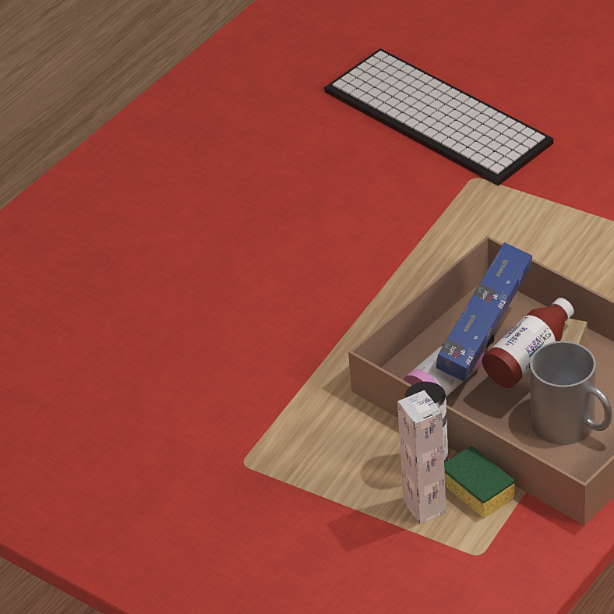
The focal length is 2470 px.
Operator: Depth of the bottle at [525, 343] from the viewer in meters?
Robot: 3.29m
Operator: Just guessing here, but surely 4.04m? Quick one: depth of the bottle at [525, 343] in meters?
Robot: 3.29m
